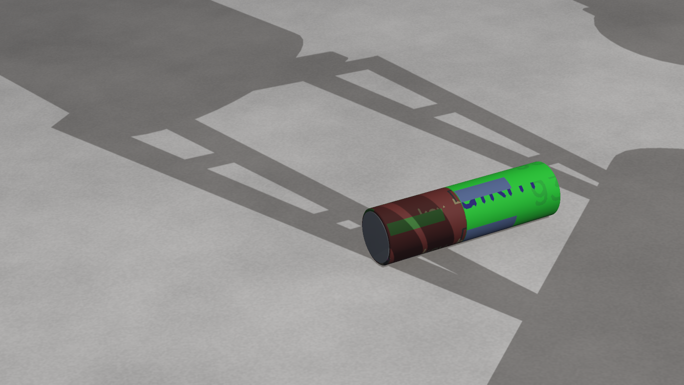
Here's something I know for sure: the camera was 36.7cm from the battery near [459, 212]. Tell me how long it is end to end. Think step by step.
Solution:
Depth = 36.7 cm, as given
Edge pixels: (364, 240), (557, 182)
Size in pixels = √((557 - 364)² + (240 - 182)²) = 202 px
Focal length ≈ 1270 px
Actual size = depth × size in pixels / focal length = 36.7 × 202 / 1270 = 5.8 cm
